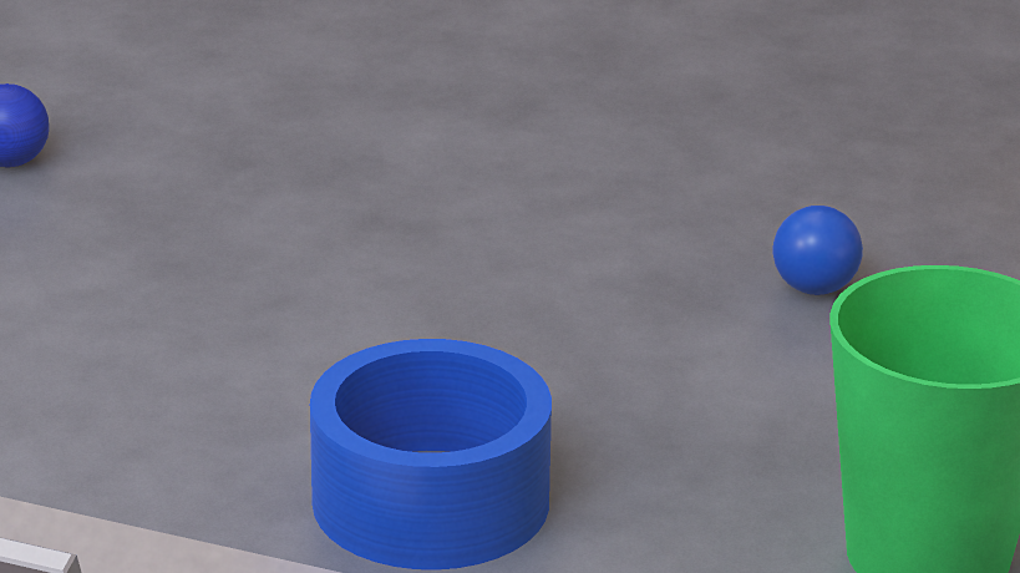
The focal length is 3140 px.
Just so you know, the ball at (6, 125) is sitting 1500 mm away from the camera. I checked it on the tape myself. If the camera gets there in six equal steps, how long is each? 250 mm
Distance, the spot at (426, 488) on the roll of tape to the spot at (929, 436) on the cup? Roughly 195 mm
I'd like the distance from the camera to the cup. Roughly 1168 mm
